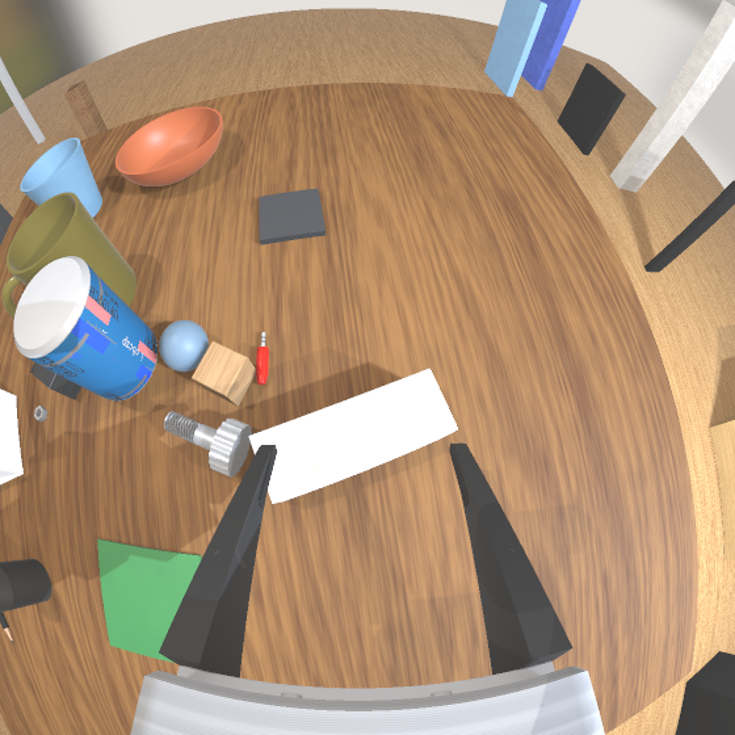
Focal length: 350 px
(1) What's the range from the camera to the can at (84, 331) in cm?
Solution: It's 16.5 cm away.
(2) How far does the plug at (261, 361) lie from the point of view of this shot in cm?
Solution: Maybe 25.6 cm.
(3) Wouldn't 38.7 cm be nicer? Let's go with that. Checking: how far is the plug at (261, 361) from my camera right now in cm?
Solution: I'd say 25.6 cm.
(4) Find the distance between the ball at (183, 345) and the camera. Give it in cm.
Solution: Somewhere near 22.8 cm.
